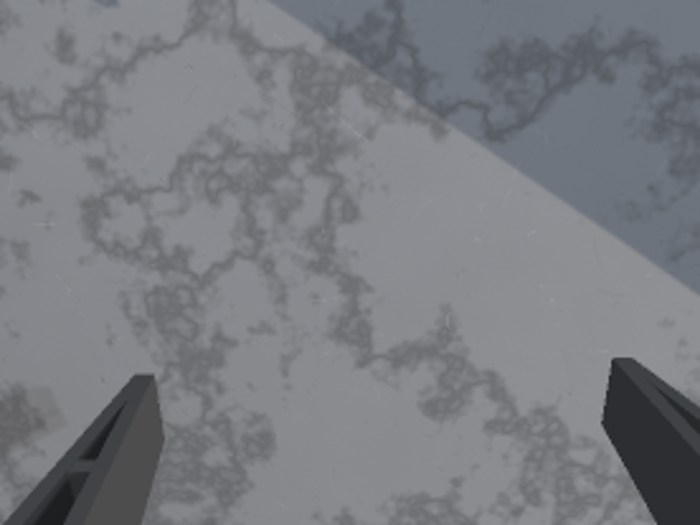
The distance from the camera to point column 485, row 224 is 0.208 meters.
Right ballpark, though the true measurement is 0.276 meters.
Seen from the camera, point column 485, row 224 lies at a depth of 0.276 meters.
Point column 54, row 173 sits 0.274 meters from the camera.
